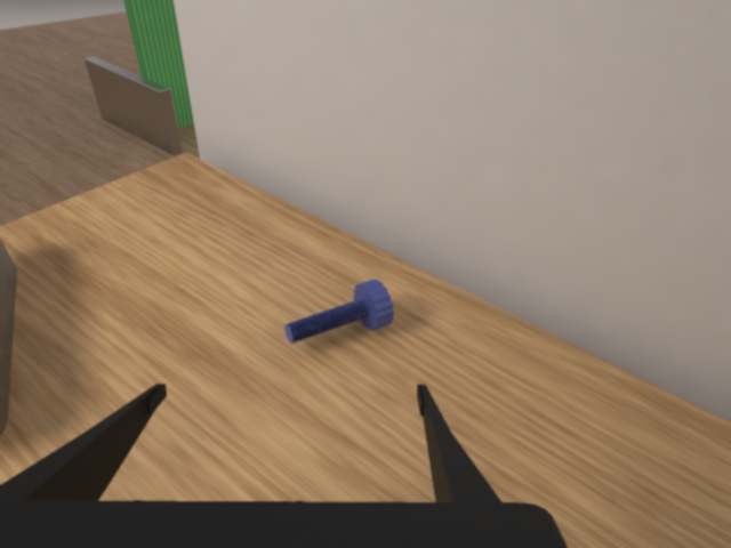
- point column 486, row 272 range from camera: 42 centimeters
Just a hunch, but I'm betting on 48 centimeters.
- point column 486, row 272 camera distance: 42 centimeters
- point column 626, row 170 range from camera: 31 centimeters
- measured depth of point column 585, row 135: 31 centimeters
